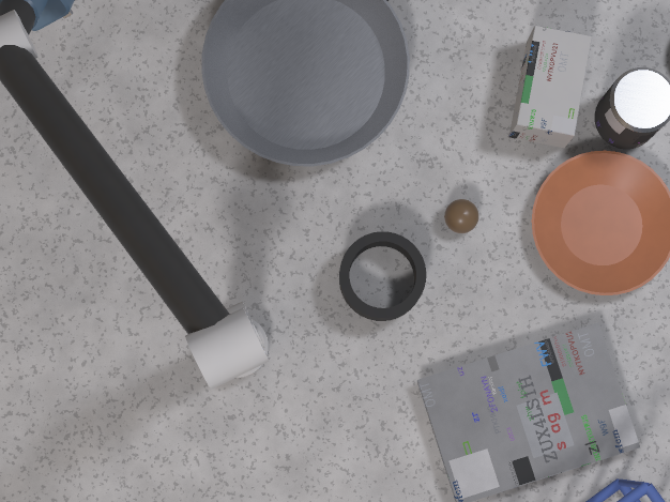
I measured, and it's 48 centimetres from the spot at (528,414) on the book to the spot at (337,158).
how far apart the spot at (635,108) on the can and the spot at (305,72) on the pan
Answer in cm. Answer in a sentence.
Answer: A string stretched from the spot at (635,108) on the can to the spot at (305,72) on the pan would measure 51 centimetres.
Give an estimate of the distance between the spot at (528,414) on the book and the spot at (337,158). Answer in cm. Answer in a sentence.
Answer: The Euclidean distance from the spot at (528,414) on the book to the spot at (337,158) measures 48 centimetres.
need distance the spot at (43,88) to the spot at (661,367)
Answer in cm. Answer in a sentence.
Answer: As the crow flies, the spot at (43,88) to the spot at (661,367) is 103 centimetres.
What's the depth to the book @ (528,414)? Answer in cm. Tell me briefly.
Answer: The depth of the book @ (528,414) is 239 centimetres.
